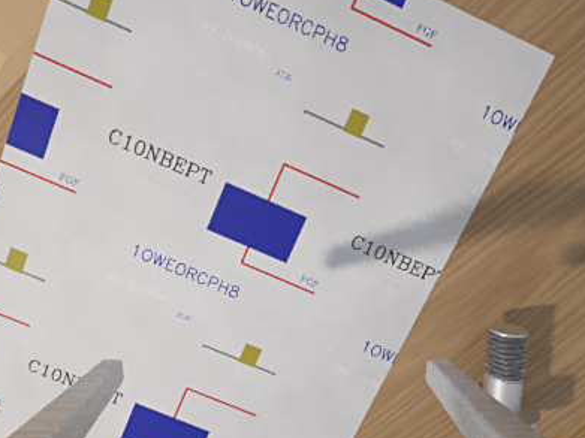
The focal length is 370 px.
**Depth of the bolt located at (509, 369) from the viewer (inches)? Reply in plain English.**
Its depth is about 6.6 inches.

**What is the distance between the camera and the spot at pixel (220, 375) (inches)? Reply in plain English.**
Somewhere near 7.2 inches.

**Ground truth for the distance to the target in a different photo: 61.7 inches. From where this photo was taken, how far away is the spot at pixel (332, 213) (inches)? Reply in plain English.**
Somewhere near 7 inches.

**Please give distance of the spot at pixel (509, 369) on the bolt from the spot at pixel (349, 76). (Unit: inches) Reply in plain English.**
Straight line: 5.8 inches.

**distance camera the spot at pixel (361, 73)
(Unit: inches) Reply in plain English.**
About 6.8 inches.

